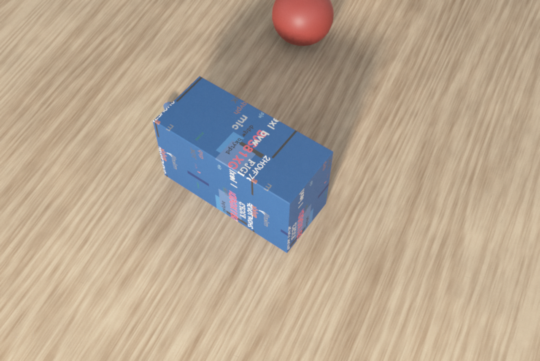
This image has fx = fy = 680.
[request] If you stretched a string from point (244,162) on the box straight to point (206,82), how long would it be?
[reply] Looks like 99 millimeters.
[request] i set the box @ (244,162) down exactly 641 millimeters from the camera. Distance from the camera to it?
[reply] The depth is 641 millimeters.
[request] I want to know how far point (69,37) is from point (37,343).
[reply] Straight line: 404 millimeters.
